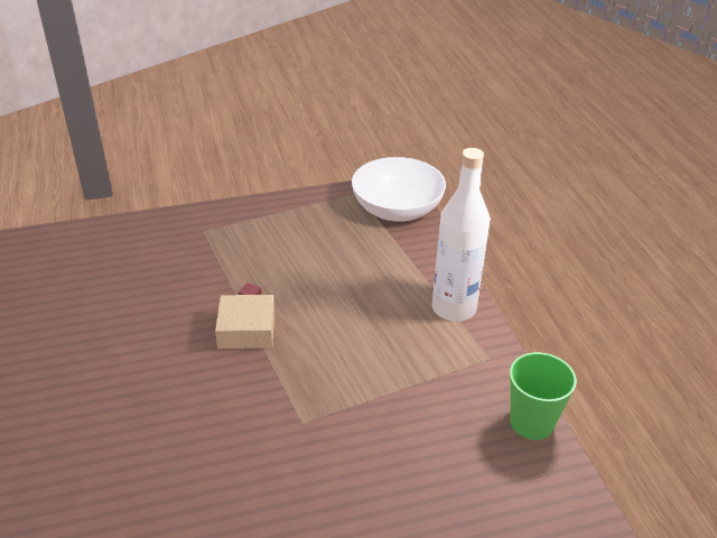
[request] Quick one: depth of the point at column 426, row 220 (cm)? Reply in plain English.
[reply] It's about 156.5cm away.
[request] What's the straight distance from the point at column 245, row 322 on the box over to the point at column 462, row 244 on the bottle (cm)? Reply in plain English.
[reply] They're about 36cm apart.
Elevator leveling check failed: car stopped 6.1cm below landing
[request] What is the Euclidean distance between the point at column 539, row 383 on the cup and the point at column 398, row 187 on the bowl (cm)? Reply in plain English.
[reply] About 58.8cm apart.
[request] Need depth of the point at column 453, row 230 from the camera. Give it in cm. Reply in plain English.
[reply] Its depth is about 123.4cm.
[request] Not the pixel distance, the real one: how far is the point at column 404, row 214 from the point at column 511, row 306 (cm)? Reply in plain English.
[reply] ~114cm
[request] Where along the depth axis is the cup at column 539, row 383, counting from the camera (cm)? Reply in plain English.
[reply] It's 118.1cm away.
